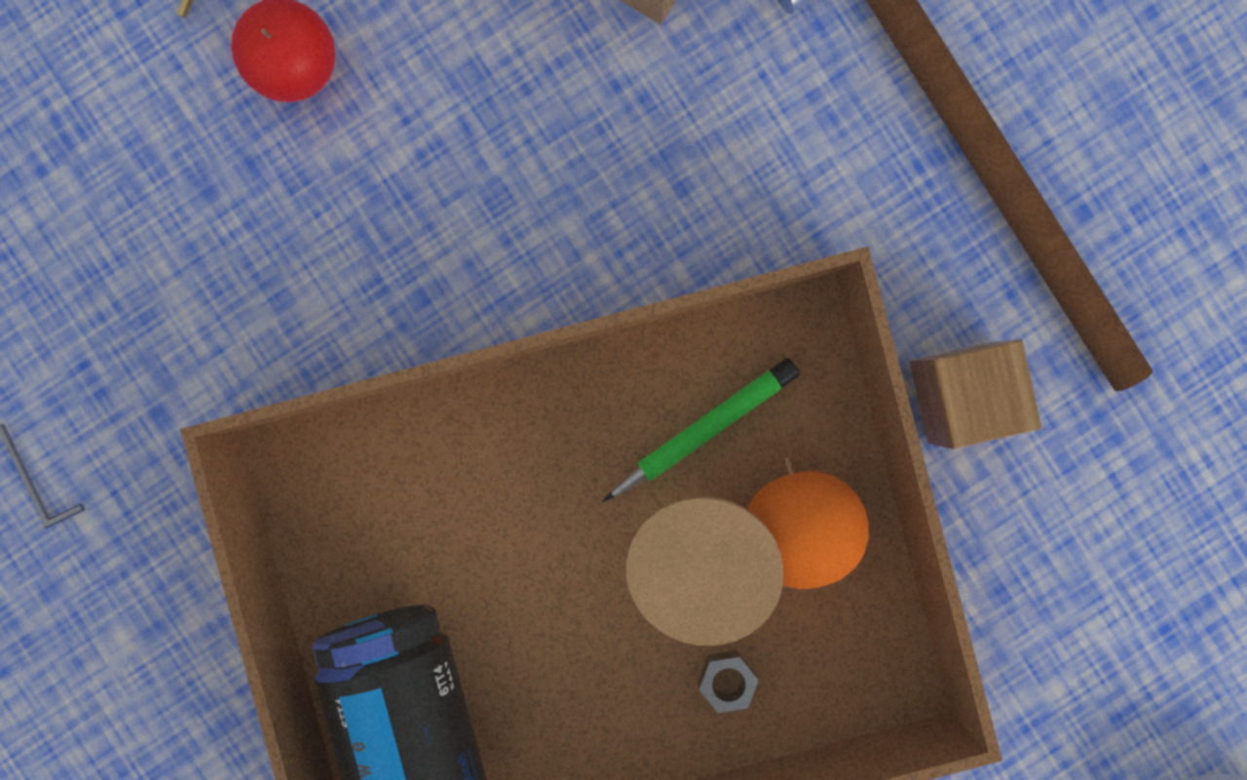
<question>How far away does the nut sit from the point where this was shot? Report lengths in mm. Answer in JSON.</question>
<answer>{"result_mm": 668}</answer>
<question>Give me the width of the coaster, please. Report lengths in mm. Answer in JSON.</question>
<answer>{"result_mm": 89}</answer>
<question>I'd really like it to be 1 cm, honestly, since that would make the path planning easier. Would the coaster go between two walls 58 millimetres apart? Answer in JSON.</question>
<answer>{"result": false}</answer>
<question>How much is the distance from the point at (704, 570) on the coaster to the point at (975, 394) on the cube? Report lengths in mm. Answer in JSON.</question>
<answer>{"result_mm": 188}</answer>
